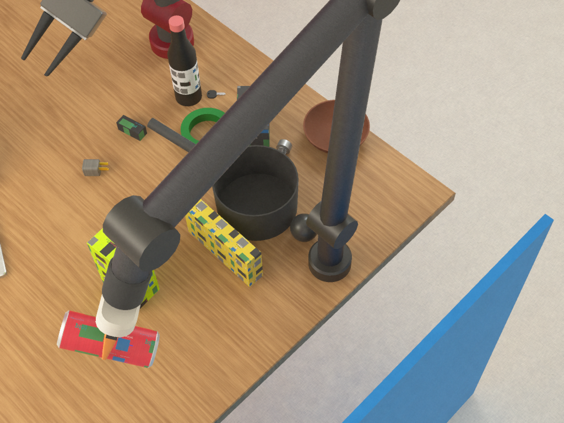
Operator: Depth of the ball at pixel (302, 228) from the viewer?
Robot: Along the camera's viewing axis, the ball at pixel (302, 228) is 1.66 m out.
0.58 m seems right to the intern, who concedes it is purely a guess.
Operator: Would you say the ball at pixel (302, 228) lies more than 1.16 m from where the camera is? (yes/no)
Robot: Yes.
